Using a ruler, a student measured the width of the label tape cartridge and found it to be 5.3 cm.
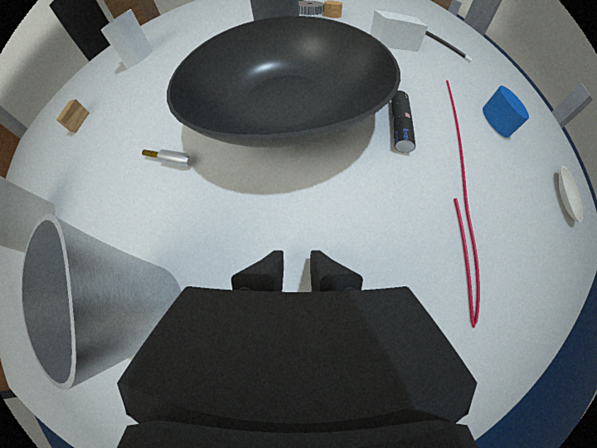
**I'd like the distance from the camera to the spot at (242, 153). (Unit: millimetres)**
164 mm.

